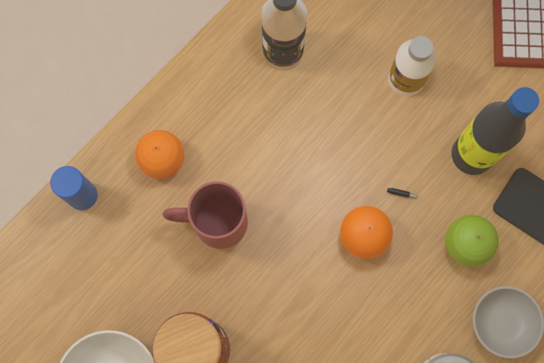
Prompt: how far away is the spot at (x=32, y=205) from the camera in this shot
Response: 1.06m

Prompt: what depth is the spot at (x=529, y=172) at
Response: 1.061m

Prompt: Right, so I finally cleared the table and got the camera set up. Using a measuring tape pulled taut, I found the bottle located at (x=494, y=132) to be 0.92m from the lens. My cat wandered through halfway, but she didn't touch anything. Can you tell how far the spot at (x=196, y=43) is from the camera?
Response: 1.117m

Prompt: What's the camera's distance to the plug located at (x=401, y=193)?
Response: 1.058m

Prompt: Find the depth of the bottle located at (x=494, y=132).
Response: 0.92m

